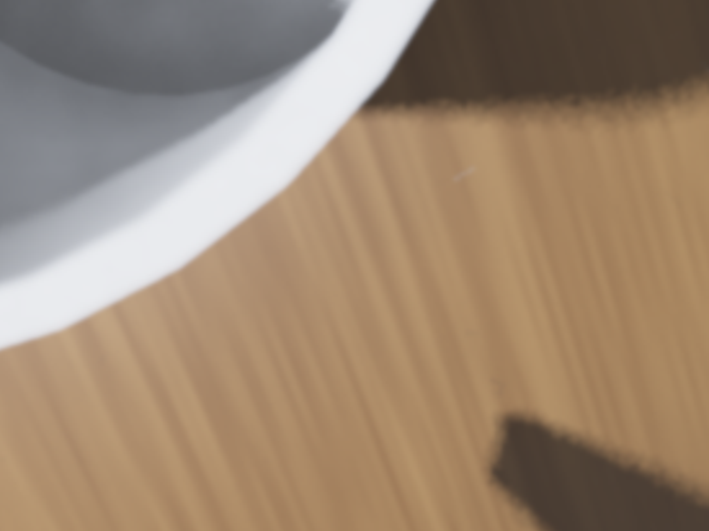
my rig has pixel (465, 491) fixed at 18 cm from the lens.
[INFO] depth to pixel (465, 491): 18 cm.
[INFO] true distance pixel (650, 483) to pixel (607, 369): 2.6 cm.
